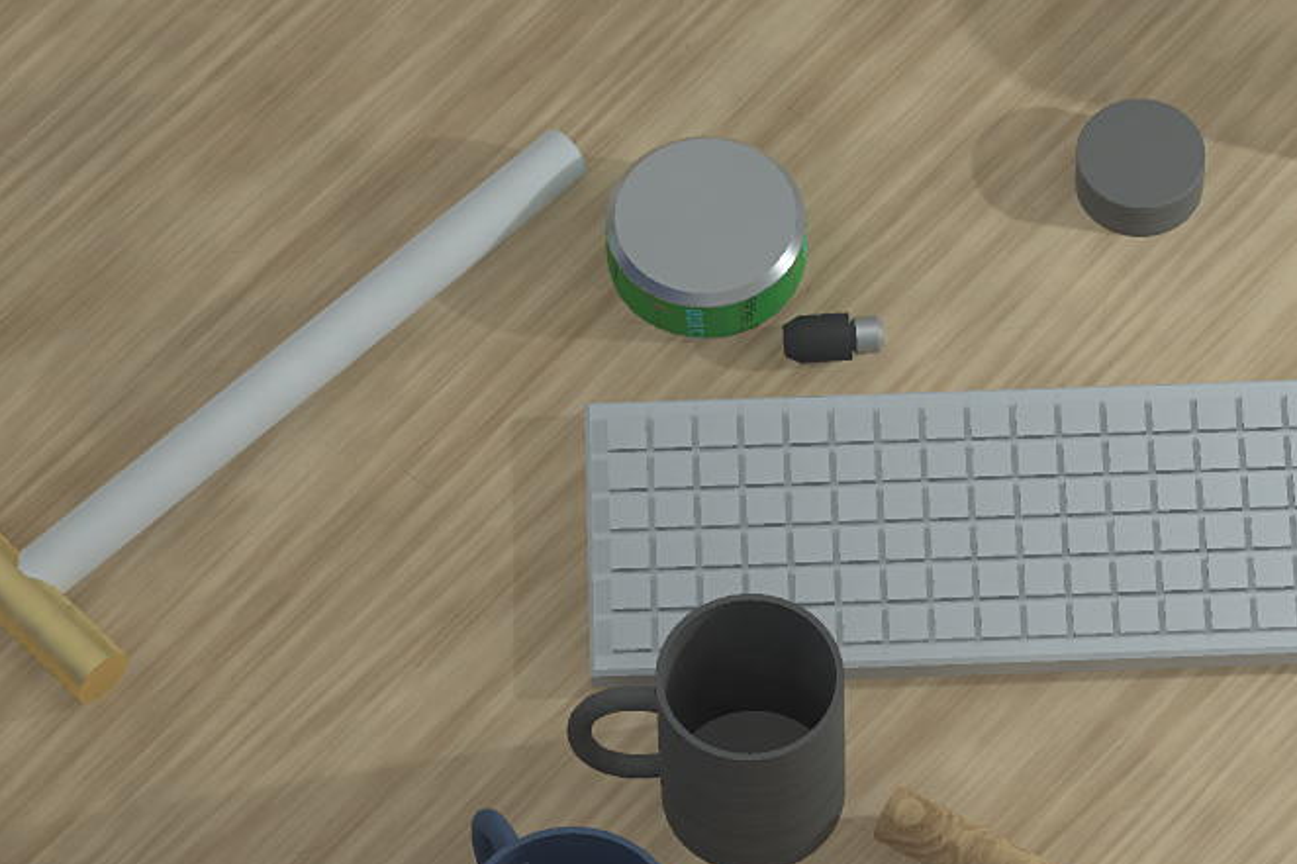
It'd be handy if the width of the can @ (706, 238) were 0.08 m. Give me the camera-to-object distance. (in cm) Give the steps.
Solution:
Physical span ~ 8.4 cm
Edges: (606, 237), (806, 237)
Apparent span = 806 - 606 = 200 px
Focal length ~ 7600 px
Distance from the camera = focal length * physical span / apparent span = 7600 * 8.4 / 200 = 319.2 cm
